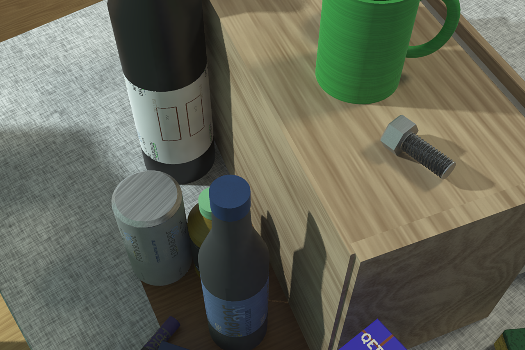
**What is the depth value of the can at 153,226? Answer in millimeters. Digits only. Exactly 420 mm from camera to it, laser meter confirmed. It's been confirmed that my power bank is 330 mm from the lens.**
420

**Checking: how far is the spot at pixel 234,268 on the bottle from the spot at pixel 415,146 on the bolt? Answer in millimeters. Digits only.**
128

